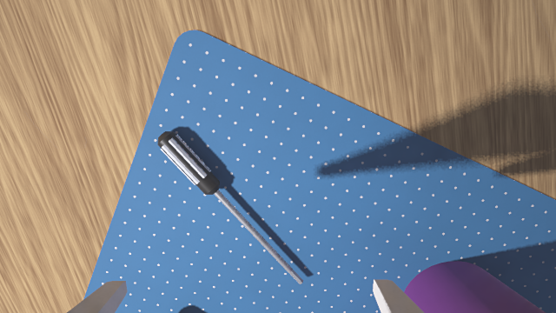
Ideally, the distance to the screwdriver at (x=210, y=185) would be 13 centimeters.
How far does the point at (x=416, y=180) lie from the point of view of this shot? 17.3 centimeters
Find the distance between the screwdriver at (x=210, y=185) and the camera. 16.4 centimeters
